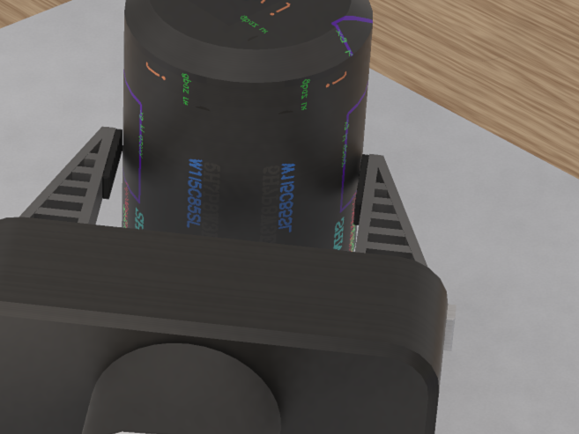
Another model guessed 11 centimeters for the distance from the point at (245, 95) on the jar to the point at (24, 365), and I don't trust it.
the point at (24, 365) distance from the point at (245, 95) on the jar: 9.2 centimeters
